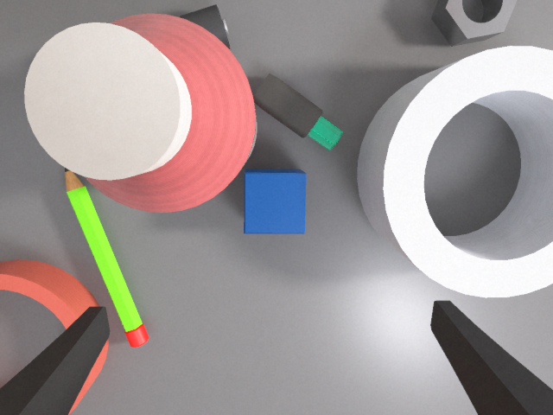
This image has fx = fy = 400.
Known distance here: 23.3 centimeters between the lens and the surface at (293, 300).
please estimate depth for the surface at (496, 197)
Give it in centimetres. 22.8 centimeters
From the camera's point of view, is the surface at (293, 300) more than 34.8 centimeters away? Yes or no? No
